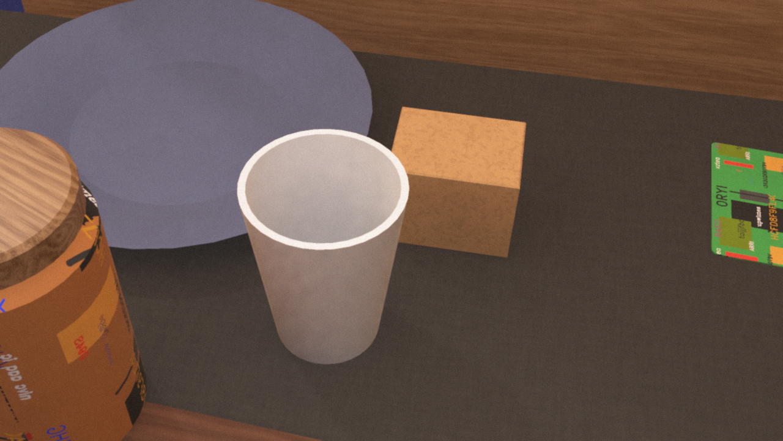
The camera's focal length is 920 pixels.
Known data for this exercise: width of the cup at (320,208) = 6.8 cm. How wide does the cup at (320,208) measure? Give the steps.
True span = 6.8 cm (from the question)
Answer: 6.8 cm
